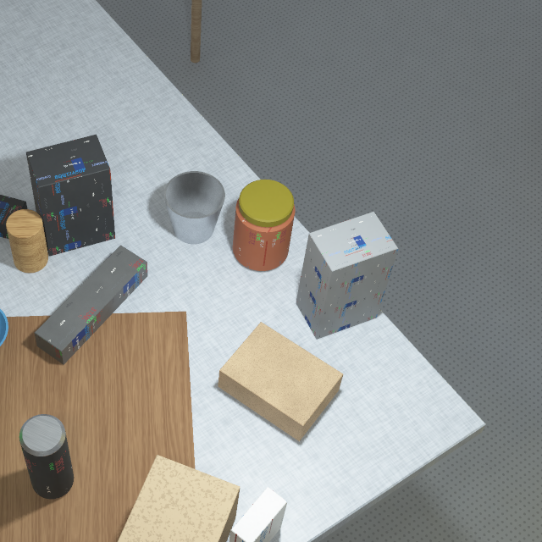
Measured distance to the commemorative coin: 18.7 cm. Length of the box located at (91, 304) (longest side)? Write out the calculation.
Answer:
Distance from the camera: about 139.3 cm
Edges: (46, 351), (137, 255)
Apparent span = sqrt((137 - 46)^2 + (351 - 255)^2) = 132 px
Focal length: about 1020 px
True span = distance from the camera * apparent span / focal length = 139.3 * 132 / 1020 = 18.0 cm
